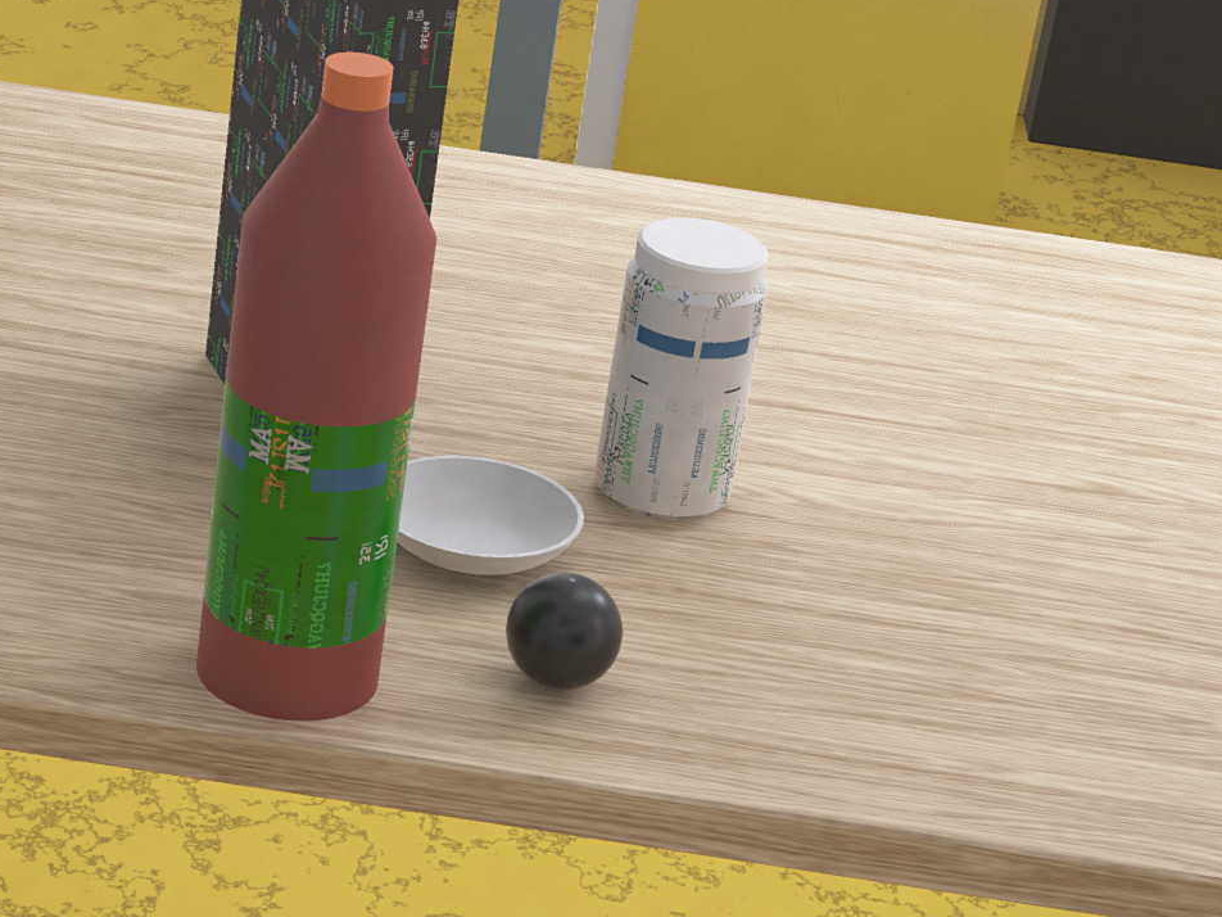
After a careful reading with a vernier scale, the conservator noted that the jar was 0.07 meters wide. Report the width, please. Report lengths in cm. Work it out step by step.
Real size = 7.0 cm (as stated)
So the width is 7.0 cm.
